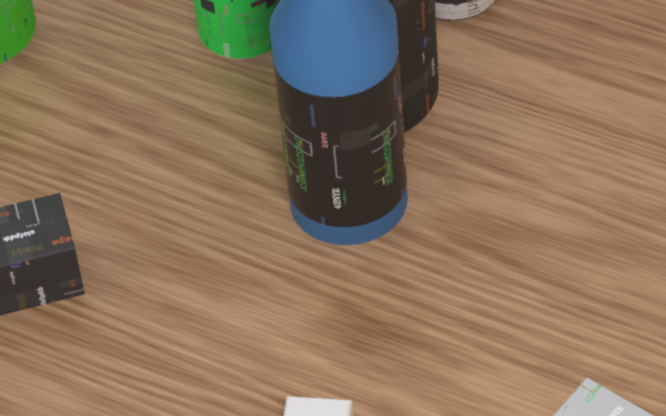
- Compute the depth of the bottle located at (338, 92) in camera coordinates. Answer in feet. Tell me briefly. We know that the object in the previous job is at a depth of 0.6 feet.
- Roughly 4.2 feet from the viewpoint.
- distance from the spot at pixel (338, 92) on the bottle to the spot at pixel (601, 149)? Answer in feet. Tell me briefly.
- Roughly 0.6 feet.
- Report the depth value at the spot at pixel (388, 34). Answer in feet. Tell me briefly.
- Roughly 4.2 feet.
